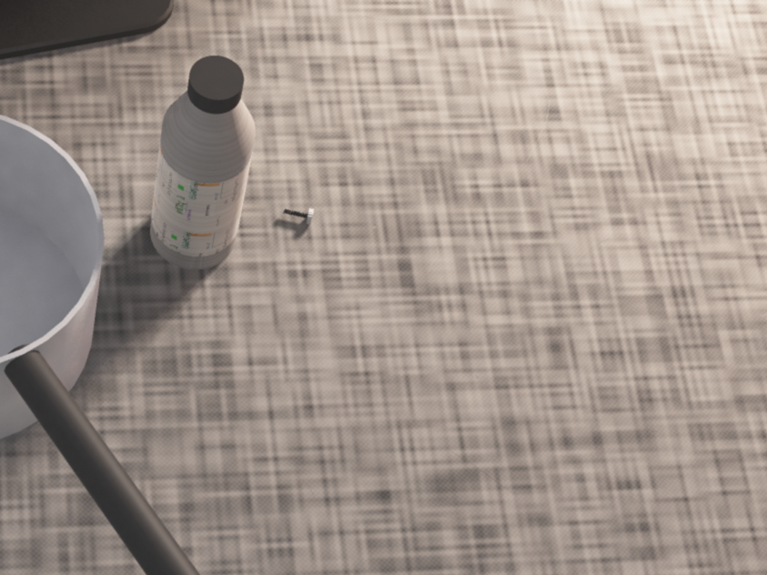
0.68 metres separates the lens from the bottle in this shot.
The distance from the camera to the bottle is 0.68 metres.
